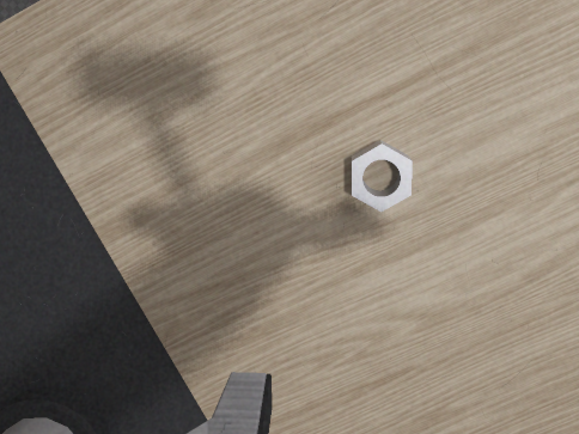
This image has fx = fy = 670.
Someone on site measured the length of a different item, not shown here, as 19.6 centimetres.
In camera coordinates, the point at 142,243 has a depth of 47.4 centimetres.
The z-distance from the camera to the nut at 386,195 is 43.2 centimetres.
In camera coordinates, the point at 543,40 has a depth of 41.8 centimetres.
